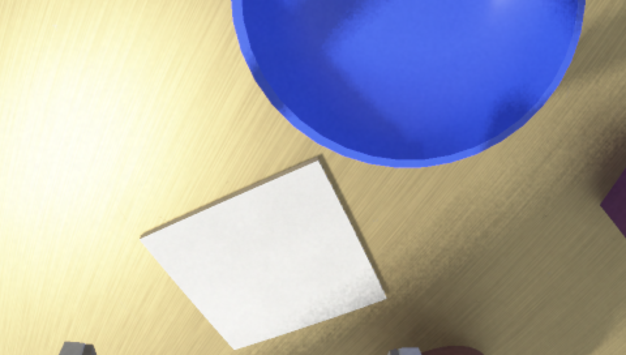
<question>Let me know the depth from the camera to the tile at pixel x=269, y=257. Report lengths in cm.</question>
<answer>21.7</answer>
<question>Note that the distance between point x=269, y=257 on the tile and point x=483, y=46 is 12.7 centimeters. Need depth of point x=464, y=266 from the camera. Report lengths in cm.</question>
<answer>23.5</answer>
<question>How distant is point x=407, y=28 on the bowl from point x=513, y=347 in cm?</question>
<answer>20.9</answer>
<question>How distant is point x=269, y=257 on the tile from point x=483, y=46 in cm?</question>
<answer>12.7</answer>
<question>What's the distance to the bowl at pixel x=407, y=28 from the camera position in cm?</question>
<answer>16.7</answer>
